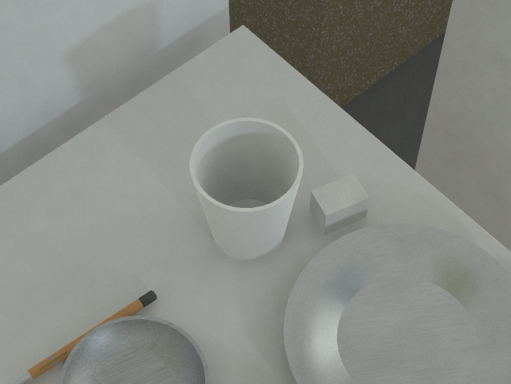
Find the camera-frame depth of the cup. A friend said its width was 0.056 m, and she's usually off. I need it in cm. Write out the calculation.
True size: about 7.7 cm
Opposite edges: (190, 171), (293, 202)
Size in pixels = sqrt((293 - 190)^2 + (202 - 171)^2) = 108 px
Focal length: about 980 px
Distance = focal length * true size / size in pixels = 980 * 7.7 / 108 = 69.9 cm
